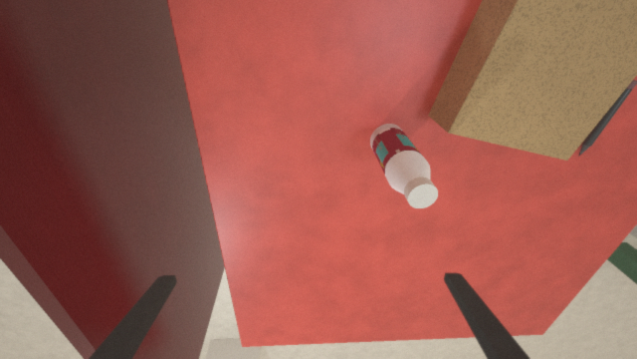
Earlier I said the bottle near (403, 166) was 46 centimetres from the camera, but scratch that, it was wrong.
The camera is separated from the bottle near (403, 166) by 29.5 centimetres.
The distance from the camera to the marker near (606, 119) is 38.3 centimetres.
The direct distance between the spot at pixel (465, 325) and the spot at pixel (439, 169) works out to 46.9 centimetres.
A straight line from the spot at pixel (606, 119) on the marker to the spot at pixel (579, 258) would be 32.3 centimetres long.
